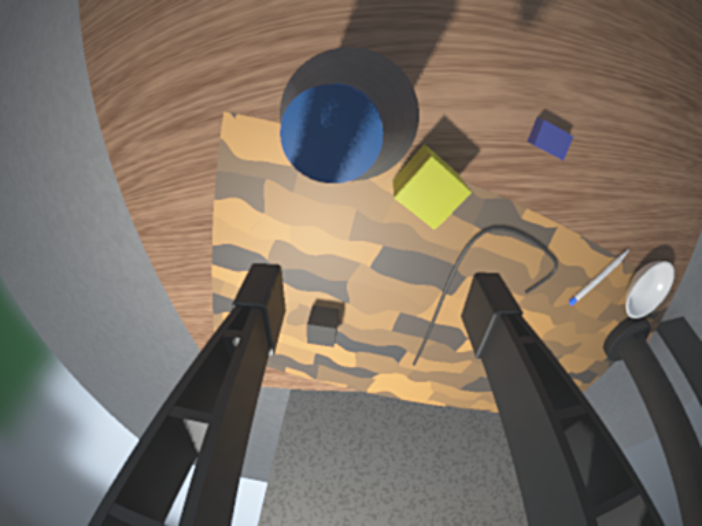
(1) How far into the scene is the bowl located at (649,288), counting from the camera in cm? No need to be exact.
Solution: Depth: 28 cm.
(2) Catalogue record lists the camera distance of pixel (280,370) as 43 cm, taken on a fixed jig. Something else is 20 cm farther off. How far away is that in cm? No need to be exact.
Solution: Going by the figure you gave, it's 63 cm.
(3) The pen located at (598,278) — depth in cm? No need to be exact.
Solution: The camera is 28 cm from the pen located at (598,278).
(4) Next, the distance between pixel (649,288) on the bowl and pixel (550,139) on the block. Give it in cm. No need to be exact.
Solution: I get 30 cm.
